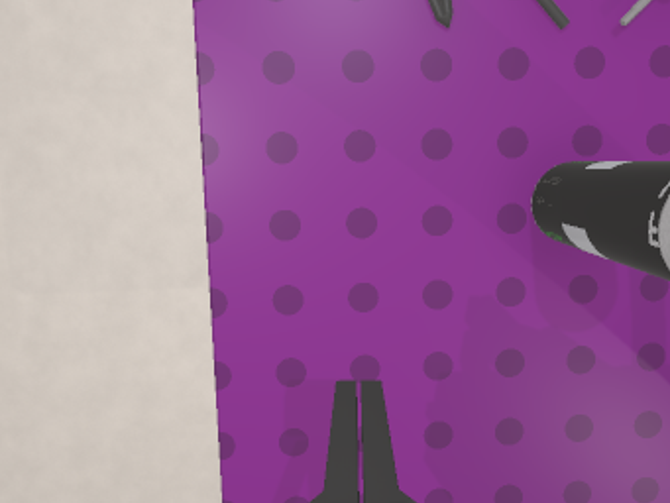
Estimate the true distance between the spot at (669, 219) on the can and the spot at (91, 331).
About 112.4 cm

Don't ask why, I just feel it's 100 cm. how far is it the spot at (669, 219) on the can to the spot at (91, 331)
About 112.4 cm

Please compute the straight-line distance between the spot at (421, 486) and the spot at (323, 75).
About 28.3 cm

